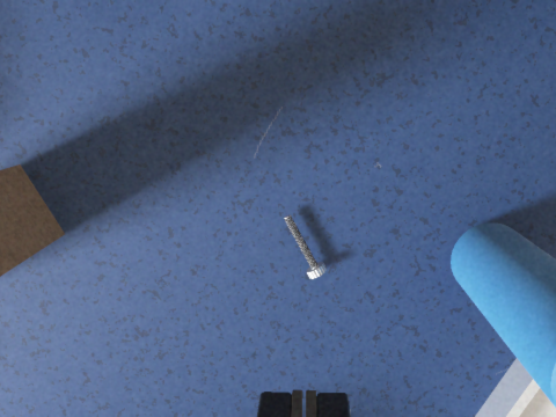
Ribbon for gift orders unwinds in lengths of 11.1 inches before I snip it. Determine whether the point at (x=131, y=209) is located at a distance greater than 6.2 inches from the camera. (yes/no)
yes
